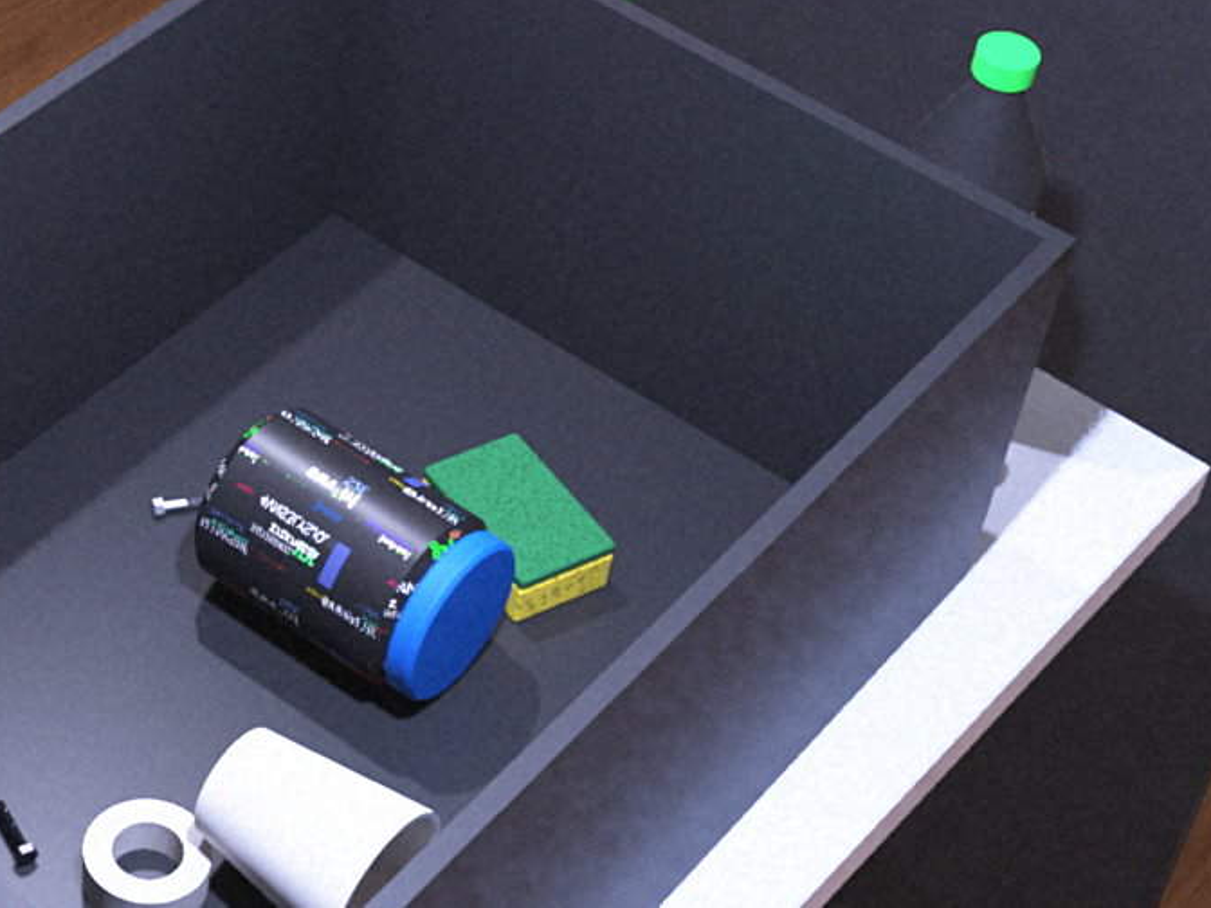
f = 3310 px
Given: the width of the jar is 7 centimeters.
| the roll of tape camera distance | 114 centimeters. |
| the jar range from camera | 118 centimeters. |
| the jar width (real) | 7 centimeters. |
